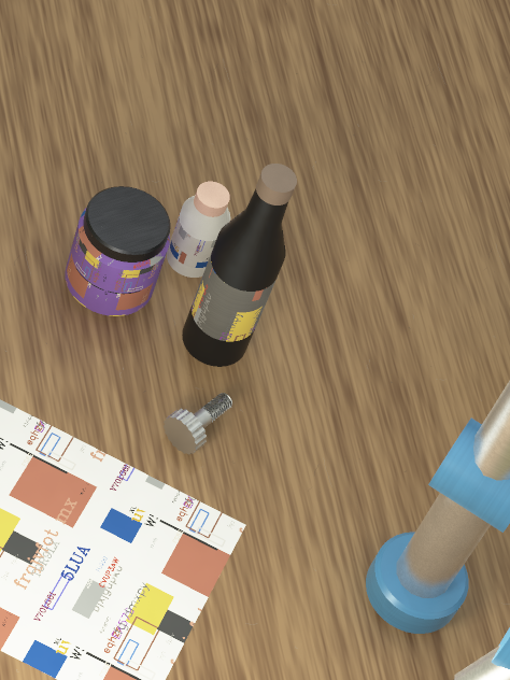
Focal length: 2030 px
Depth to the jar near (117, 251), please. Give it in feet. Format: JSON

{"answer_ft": 5.7}

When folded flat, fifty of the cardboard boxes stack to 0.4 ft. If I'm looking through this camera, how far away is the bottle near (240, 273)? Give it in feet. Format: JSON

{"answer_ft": 5.6}

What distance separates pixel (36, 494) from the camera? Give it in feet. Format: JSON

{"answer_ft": 5.6}

